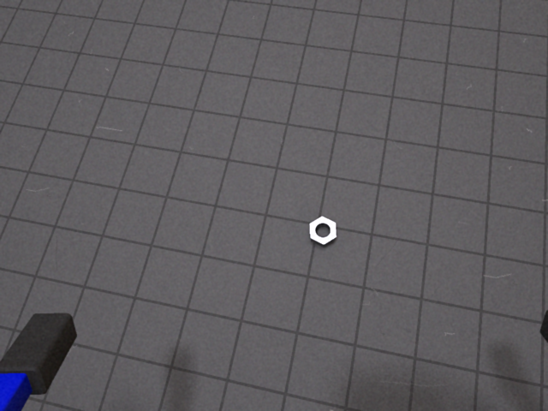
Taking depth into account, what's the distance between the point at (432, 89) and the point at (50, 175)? About 171 mm
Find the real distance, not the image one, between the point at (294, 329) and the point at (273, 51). About 126 mm
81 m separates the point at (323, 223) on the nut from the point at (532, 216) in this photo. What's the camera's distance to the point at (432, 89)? About 203 mm
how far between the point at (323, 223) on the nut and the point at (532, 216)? That 81 m doesn't fit this picture. I'd estimate 81 mm.
